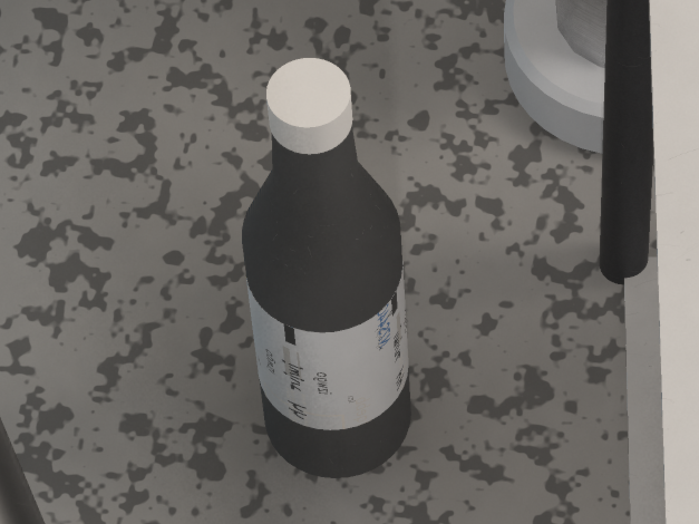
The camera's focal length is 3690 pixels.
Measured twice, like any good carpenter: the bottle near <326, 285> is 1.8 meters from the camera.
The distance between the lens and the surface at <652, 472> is 1.9 meters.
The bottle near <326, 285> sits 1.8 meters from the camera.
